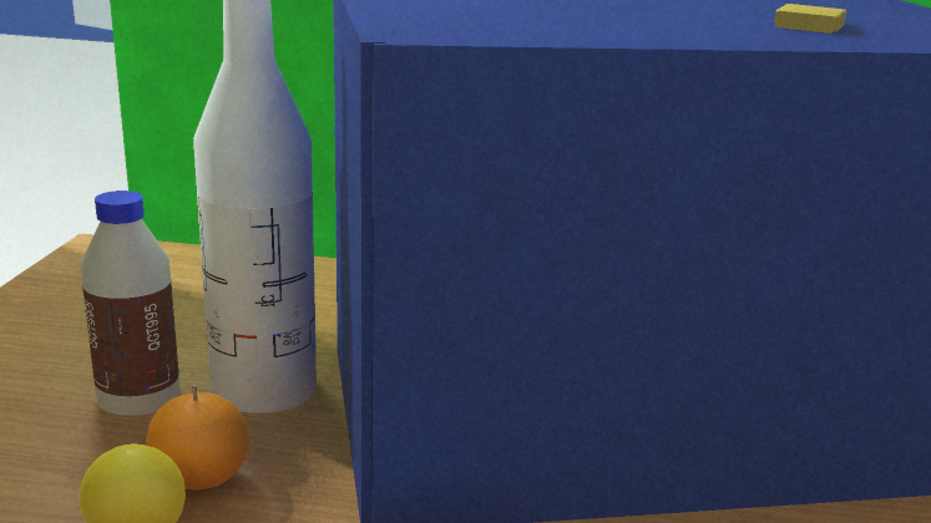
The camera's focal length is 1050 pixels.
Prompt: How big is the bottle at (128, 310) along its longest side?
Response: 15.3 cm

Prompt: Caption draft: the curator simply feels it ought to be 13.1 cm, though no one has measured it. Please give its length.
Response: 15.3 cm

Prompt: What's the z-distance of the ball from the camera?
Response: 56.6 cm

